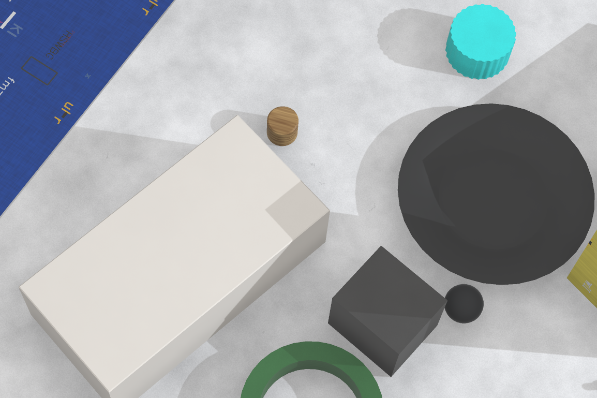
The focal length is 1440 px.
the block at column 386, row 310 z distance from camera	102.4cm
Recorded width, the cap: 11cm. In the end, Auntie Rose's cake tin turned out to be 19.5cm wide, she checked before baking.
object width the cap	11cm
